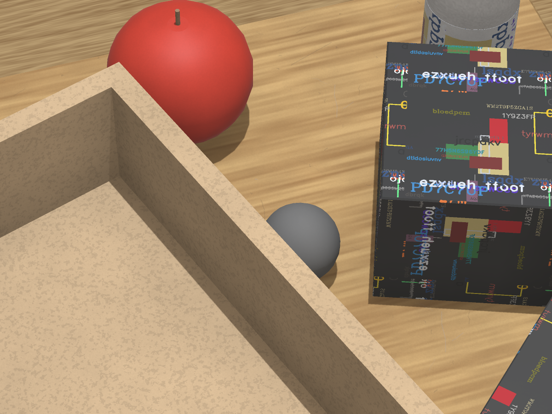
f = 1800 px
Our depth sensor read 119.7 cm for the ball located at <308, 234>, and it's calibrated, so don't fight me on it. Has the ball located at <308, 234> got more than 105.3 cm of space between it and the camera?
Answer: yes
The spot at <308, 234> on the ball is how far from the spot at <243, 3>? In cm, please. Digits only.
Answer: 170.9
